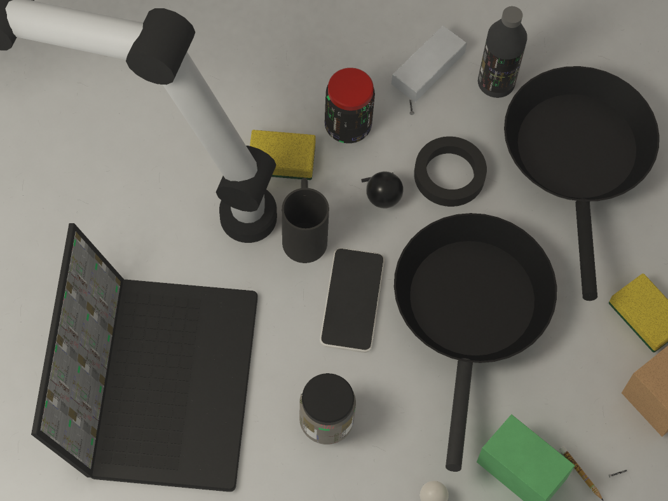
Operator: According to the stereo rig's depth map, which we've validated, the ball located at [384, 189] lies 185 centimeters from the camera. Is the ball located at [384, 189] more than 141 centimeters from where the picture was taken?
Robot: yes
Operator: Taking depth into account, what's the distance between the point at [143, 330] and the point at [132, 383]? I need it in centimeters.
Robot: about 7 centimeters
